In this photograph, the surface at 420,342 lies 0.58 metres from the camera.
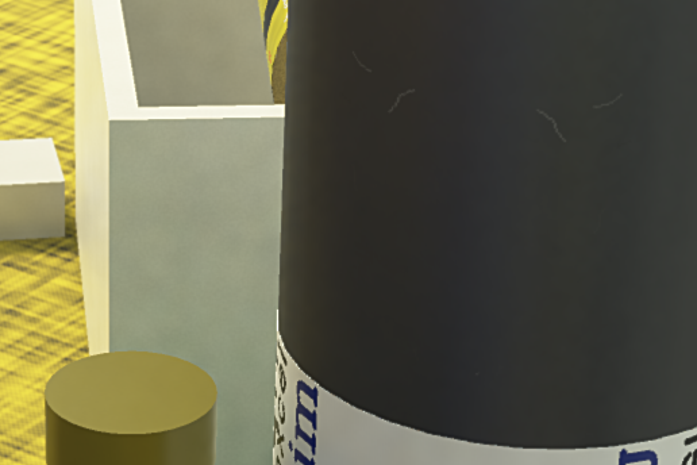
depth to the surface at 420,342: 0.58 metres
